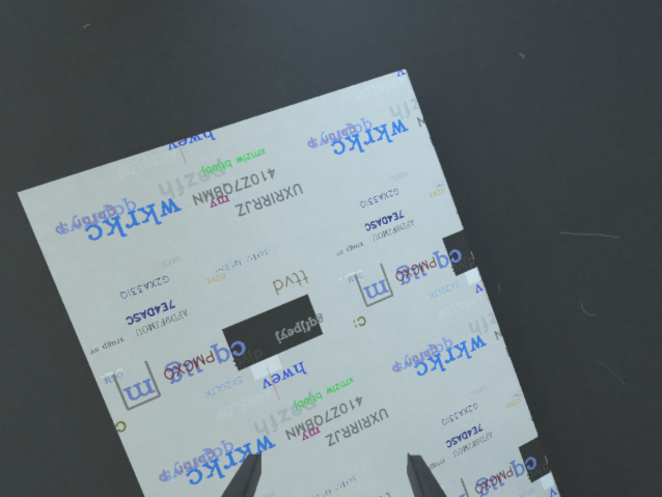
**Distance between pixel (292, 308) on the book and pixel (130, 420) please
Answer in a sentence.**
From pixel (292, 308) on the book to pixel (130, 420) it is 3 inches.

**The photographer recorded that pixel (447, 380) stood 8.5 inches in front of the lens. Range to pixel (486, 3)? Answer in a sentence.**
Pixel (486, 3) sits 9.8 inches from the camera.

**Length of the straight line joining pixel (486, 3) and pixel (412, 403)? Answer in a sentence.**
From pixel (486, 3) to pixel (412, 403) it is 7.9 inches.

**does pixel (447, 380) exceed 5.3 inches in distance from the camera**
yes

